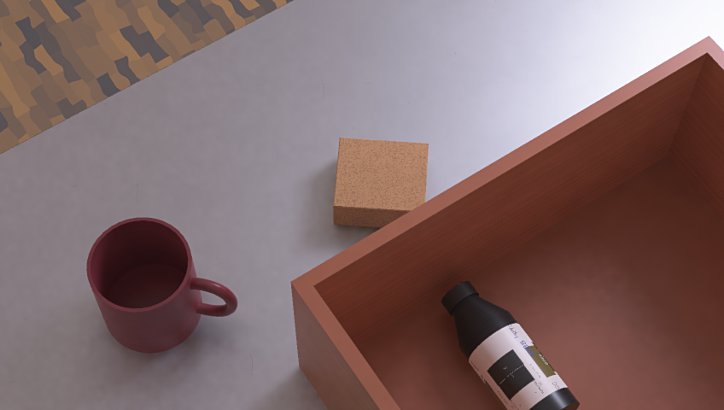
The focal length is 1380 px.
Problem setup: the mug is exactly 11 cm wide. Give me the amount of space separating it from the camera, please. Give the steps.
Physical size = 11.0 cm (given)
Opposite edges: (101, 310), (191, 258)
Size in pixels = √((191 − 101)² + (310 − 258)²) = 104 px
Distance from the camera = focal length × physical size / size in pixels = 1380 × 11.0 / 104 = 146.0 cm
